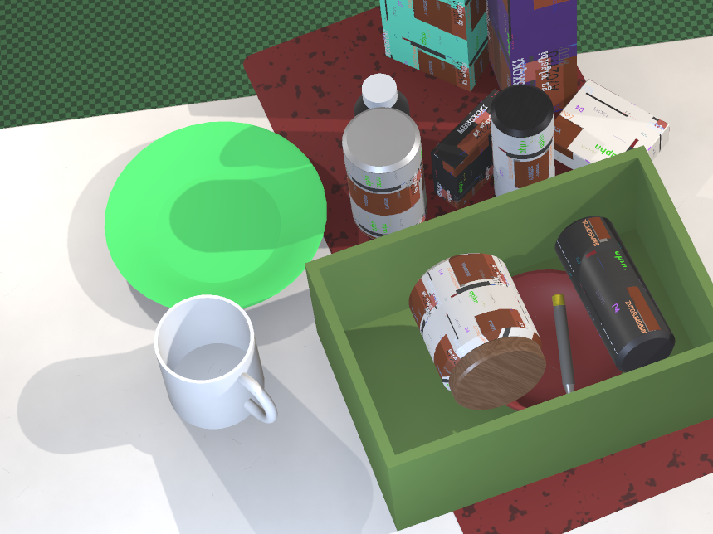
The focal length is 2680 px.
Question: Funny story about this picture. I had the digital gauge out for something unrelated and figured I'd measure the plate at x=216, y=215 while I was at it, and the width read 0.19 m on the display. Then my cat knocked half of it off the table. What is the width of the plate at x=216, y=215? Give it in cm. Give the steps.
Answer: Physical size ≈ 19.0 cm (from the question)
No estimate is needed, so the answer is 19.0 cm.
